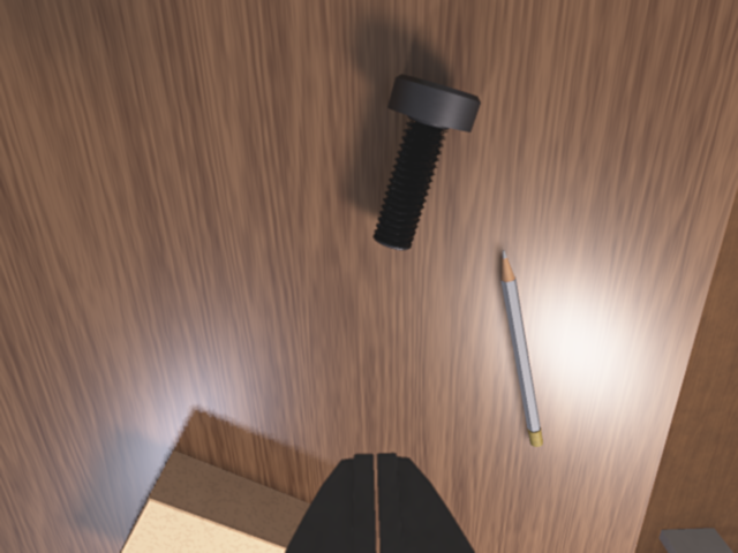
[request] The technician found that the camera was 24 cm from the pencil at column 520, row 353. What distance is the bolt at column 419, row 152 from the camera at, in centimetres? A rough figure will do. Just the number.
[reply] 18
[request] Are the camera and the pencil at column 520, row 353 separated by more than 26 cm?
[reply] No.
